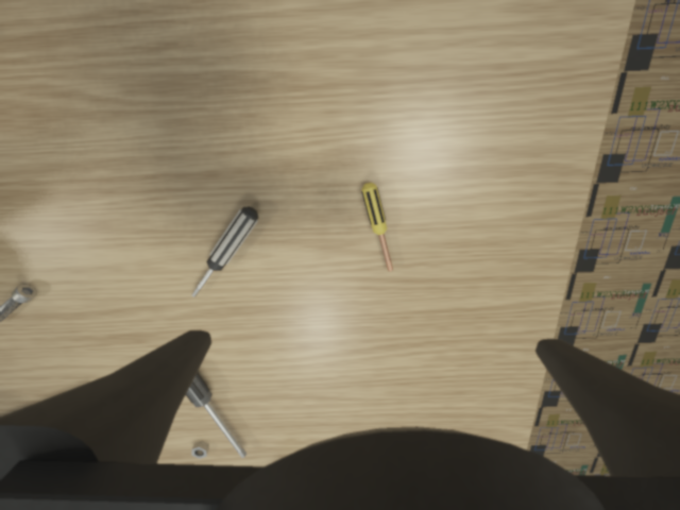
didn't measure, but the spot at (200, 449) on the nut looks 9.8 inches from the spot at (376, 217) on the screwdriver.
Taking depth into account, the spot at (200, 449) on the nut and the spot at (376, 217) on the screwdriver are 13.1 inches apart.
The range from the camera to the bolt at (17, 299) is 11.1 inches.
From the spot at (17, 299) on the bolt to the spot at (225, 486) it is 13.8 inches.
